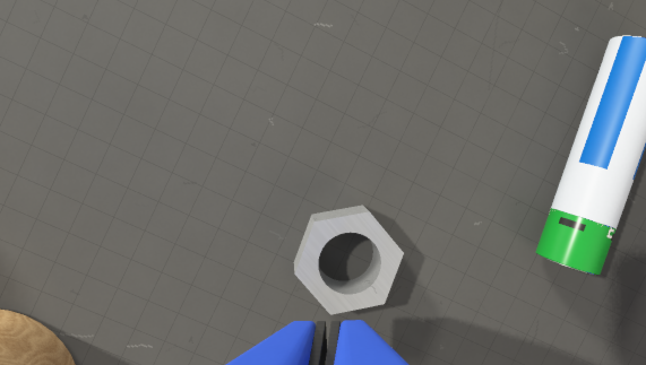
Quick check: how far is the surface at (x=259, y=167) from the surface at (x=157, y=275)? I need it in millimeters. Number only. 41
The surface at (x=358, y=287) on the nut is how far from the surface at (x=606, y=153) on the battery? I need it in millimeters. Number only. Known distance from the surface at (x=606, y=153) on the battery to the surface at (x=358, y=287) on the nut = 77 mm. 77
